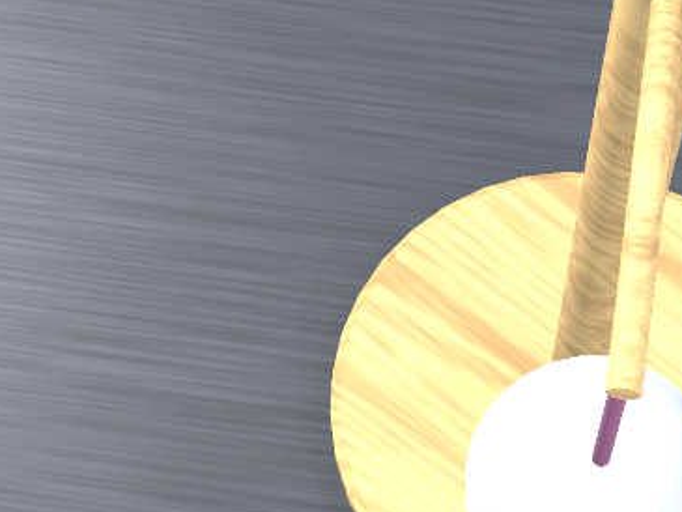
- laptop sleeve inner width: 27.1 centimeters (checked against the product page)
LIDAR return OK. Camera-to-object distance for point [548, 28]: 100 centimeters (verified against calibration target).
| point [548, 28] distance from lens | 100 centimeters. |
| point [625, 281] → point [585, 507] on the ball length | 9.3 centimeters. |
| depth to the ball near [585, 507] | 65.5 centimeters. |
